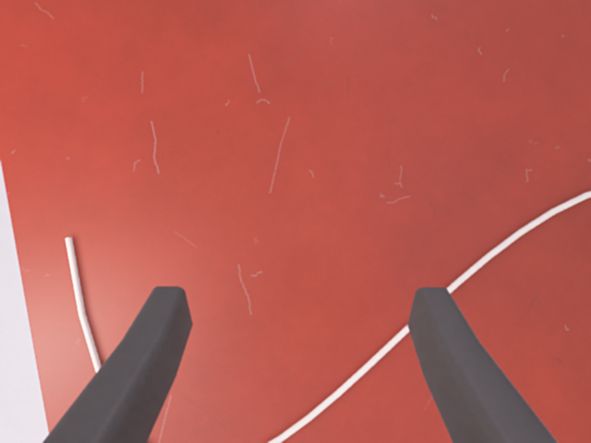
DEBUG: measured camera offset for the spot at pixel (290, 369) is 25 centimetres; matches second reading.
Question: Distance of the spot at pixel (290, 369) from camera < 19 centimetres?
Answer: No.

